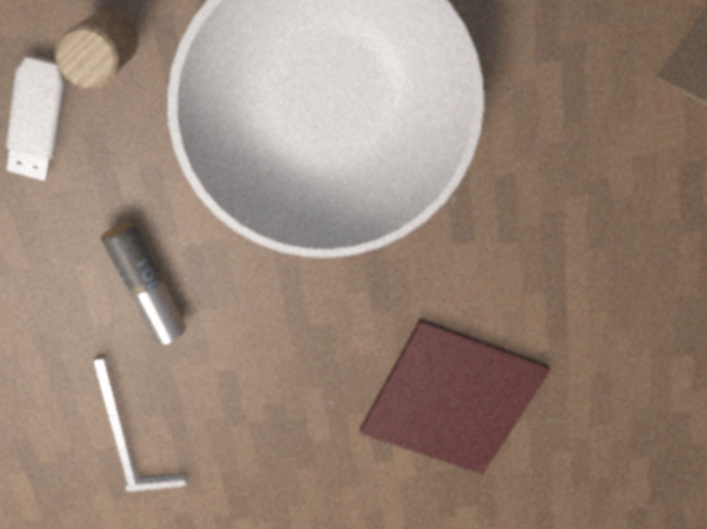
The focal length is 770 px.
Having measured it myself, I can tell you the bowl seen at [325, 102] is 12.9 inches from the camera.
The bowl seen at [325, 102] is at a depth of 12.9 inches.
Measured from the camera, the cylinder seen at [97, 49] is 10.7 inches away.
